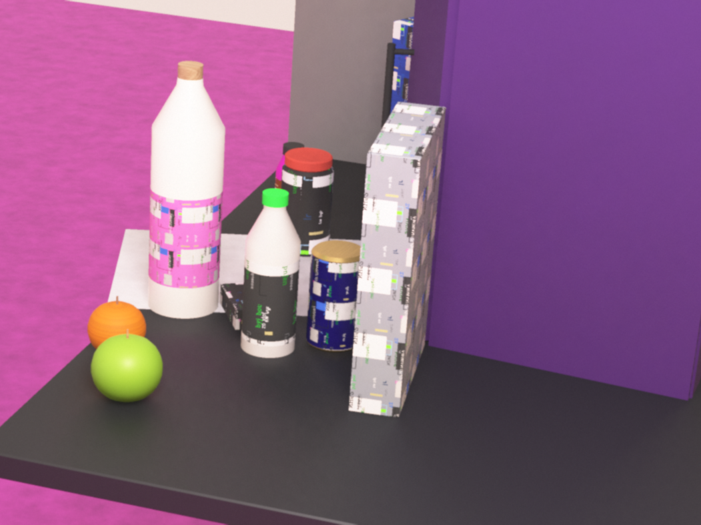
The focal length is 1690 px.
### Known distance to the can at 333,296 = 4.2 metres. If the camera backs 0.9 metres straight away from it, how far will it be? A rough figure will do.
5.1 metres

